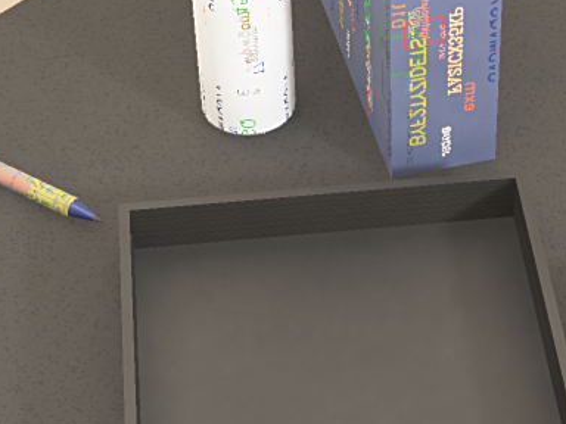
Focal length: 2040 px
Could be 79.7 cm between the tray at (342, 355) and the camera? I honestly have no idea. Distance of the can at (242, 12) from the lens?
Approx. 107.9 cm
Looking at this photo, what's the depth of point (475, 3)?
Approx. 104.3 cm
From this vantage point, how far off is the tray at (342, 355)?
Approx. 102.2 cm
